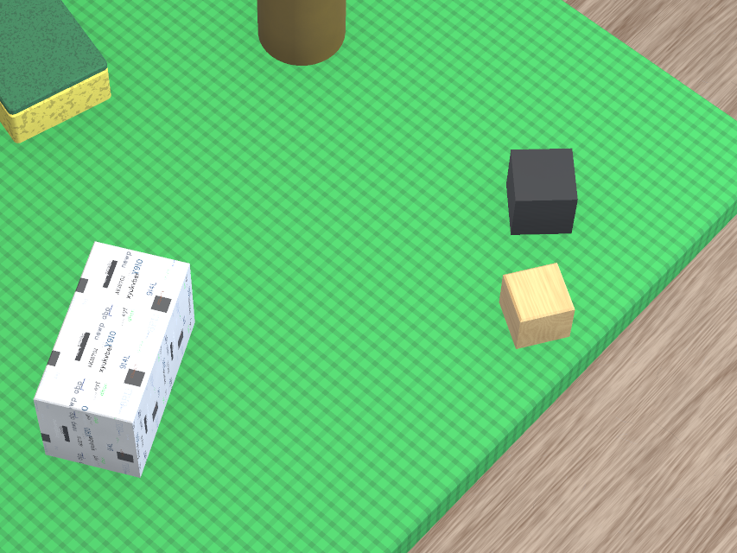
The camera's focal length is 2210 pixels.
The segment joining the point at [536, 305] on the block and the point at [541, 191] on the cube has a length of 0.08 meters.
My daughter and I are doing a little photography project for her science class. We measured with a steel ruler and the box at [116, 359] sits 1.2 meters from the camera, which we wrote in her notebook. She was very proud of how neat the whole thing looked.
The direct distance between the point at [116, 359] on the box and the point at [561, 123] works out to 0.34 meters.
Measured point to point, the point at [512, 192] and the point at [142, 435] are 0.27 meters apart.
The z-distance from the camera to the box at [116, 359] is 1.2 meters.
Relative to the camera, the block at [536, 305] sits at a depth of 1.26 meters.
